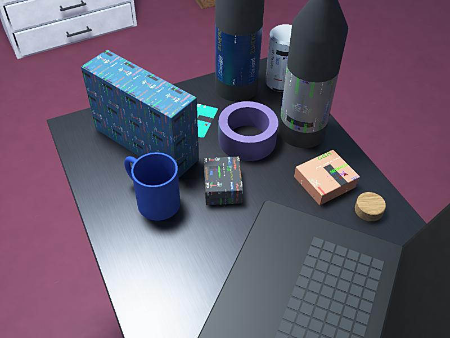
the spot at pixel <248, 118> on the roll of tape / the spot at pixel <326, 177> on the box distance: 19.8 cm
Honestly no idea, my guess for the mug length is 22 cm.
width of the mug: 6.9 cm
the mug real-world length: 11 cm
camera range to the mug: 87.3 cm
